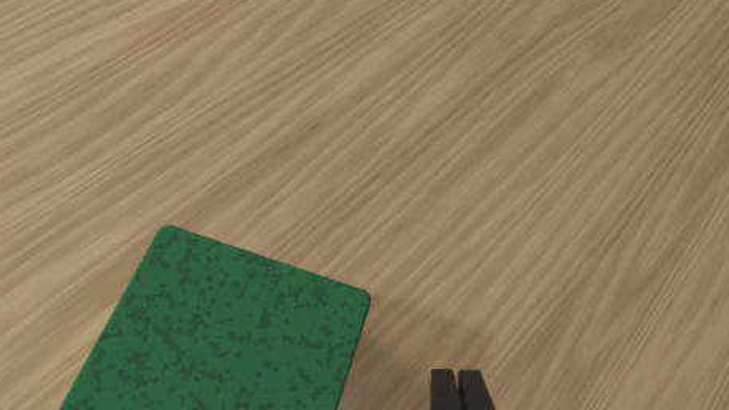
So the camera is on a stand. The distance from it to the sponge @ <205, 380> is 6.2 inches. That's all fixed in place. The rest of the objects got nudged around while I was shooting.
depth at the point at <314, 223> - 8.8 inches
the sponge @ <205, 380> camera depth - 6.2 inches
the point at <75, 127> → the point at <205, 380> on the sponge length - 4.9 inches
